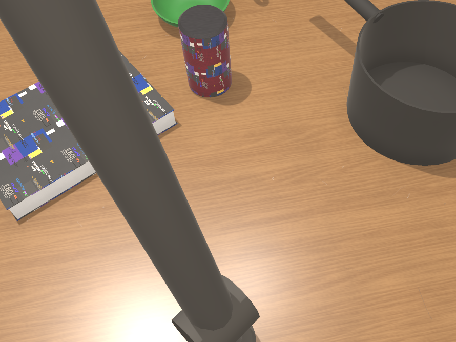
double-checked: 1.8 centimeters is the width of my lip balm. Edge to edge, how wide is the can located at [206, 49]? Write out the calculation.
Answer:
Depth ~ 68.6 cm
Edges: (183, 53), (229, 48)
Apparent span = sqrt((229 - 183)**2 + (53 - 48)**2) = 46 px
Focal length ~ 500 px
Actual span = depth * apparent span / focal length = 68.6 * 46 / 500 = 6.3 cm
